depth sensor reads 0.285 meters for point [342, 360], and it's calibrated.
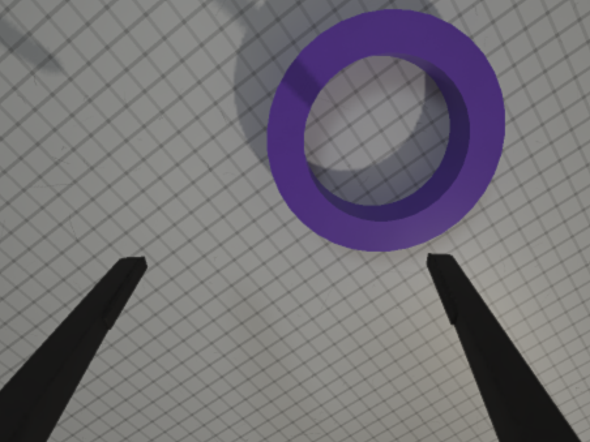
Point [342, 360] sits 0.285 meters from the camera.
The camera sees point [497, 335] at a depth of 0.11 meters.
